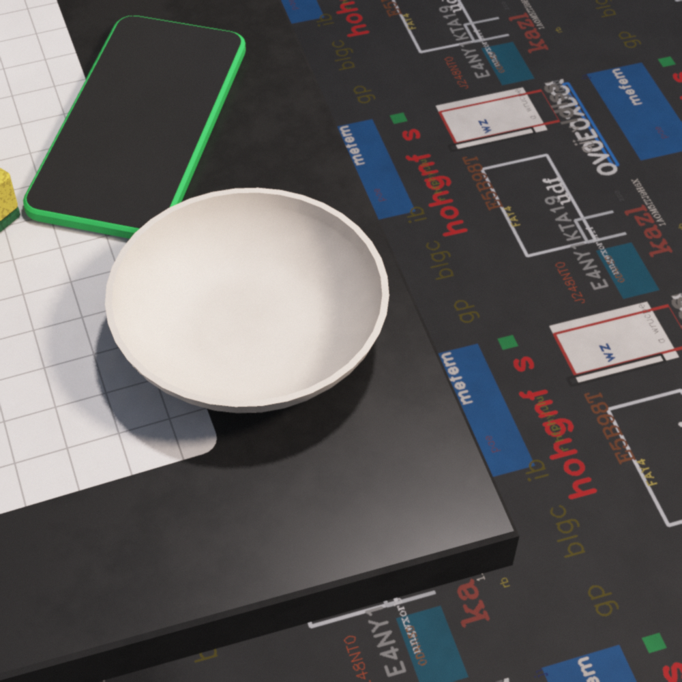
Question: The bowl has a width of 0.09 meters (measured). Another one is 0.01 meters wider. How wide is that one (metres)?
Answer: 0.1 meters

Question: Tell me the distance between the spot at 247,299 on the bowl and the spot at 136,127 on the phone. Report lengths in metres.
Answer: 0.09 meters

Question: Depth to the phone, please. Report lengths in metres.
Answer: 0.5 meters

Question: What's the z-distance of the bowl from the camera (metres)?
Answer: 0.46 meters

